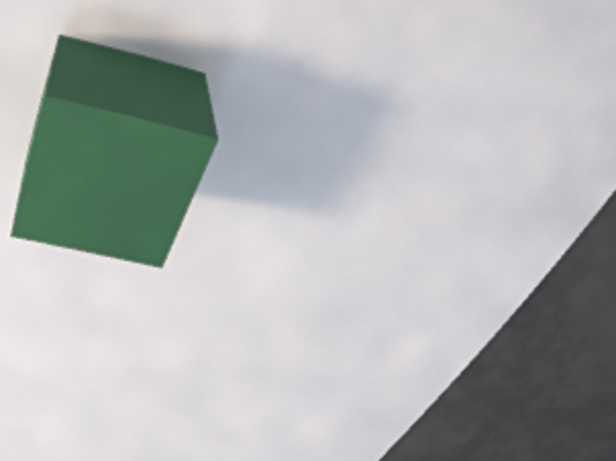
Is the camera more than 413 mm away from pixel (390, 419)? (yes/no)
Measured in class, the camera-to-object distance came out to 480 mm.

Yes

